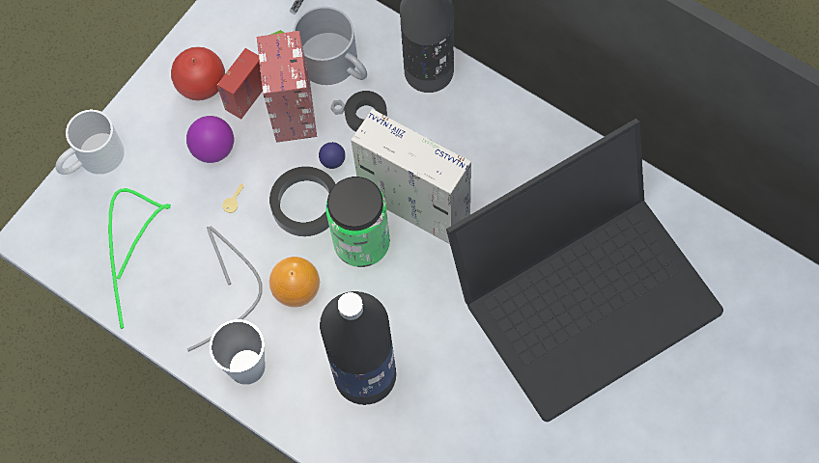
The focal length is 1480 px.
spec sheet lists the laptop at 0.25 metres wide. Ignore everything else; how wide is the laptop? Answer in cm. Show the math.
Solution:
True size = 25.0 cm (as stated)
Answer: 25.0 cm
